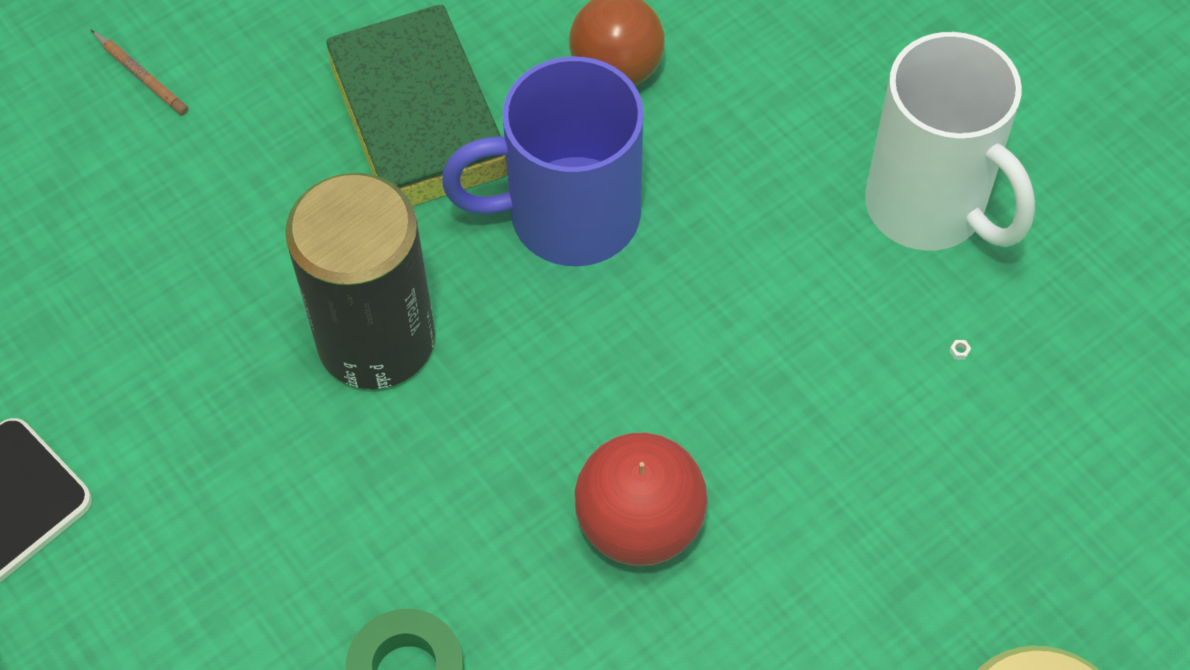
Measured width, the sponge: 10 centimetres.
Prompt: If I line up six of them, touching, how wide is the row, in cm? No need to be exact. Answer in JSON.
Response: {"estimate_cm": 60}

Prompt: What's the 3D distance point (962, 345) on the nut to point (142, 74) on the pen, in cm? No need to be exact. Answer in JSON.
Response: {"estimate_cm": 67}

